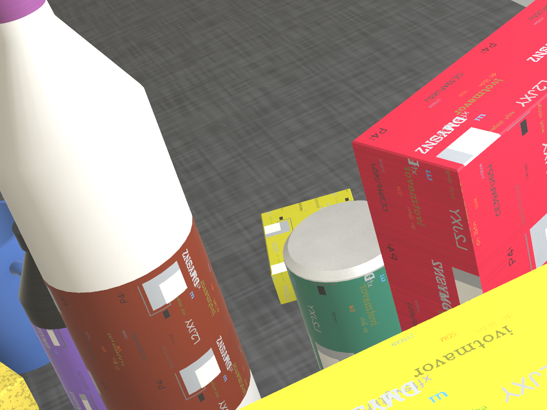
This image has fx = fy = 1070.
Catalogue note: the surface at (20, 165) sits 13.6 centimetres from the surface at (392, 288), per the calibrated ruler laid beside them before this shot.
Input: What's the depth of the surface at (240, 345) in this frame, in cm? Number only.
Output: 45.2
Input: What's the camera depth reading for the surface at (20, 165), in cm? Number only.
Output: 36.7
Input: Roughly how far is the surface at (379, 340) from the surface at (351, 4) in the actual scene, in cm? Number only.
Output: 44.2
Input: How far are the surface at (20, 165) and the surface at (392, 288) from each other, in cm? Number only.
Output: 13.6
